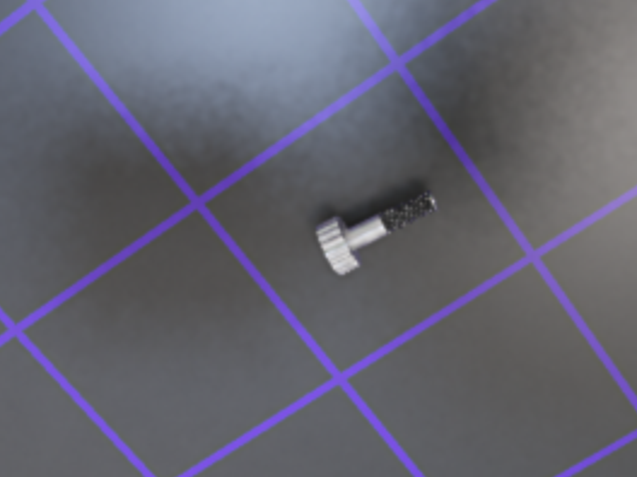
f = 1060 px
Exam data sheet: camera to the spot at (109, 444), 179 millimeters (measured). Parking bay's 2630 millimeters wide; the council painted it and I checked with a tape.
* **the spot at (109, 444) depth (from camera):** 179 millimeters
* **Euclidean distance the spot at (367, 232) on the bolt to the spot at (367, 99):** 20 millimeters
